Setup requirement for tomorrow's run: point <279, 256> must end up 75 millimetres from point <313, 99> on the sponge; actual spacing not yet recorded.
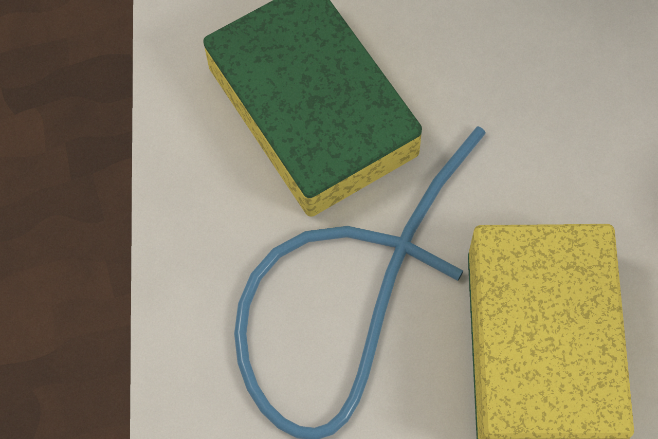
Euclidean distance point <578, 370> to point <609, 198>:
117 millimetres
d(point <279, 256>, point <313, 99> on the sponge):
84 millimetres
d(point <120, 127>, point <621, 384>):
1048 millimetres
